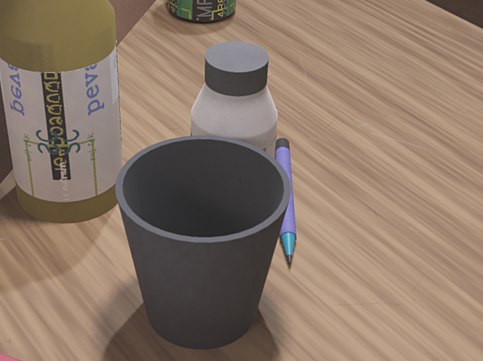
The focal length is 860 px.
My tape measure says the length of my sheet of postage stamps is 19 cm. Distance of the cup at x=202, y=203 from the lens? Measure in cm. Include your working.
Actual span ≈ 9.6 cm
Edges: (189, 136), (241, 337)
Span in pixels = √((241 − 189)² + (337 − 136)²) = 208 px
Distance = focal length × actual span ÷ span in pixels = 860 × 9.6 ÷ 208 = 39.7 cm
